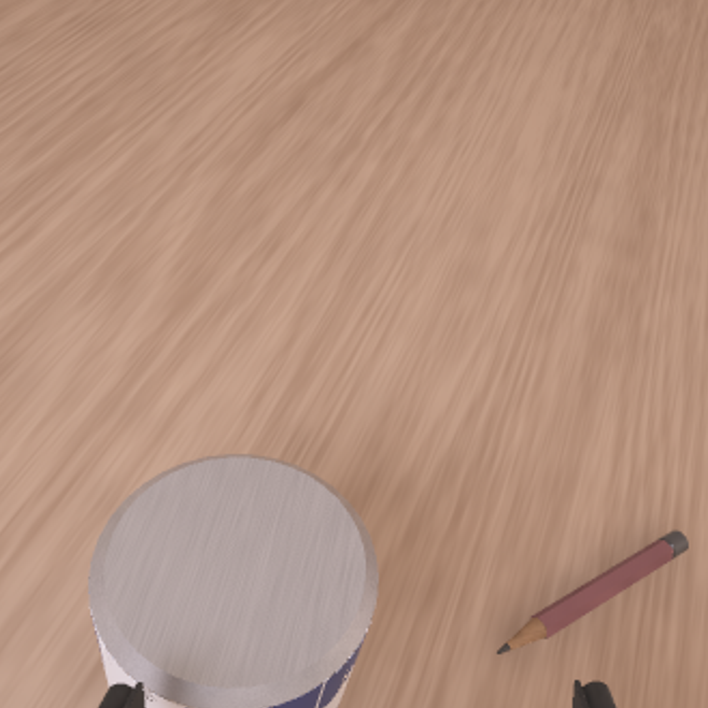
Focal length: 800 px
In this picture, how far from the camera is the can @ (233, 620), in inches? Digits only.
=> 7.7
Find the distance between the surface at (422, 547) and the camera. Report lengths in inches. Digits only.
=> 13.5
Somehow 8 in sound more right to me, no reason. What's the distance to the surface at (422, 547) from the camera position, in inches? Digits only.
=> 13.5
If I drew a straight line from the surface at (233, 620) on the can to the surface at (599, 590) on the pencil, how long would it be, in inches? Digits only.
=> 7.5
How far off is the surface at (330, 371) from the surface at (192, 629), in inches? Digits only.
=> 8.7
